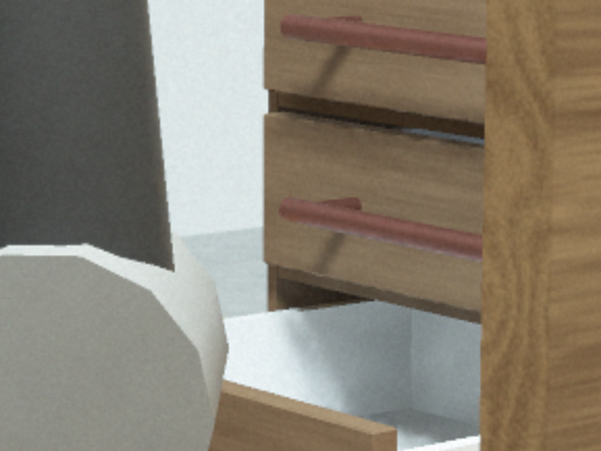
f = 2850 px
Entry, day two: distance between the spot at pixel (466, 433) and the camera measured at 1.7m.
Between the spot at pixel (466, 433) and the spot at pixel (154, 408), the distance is 0.72m.
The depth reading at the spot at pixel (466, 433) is 1.7m.
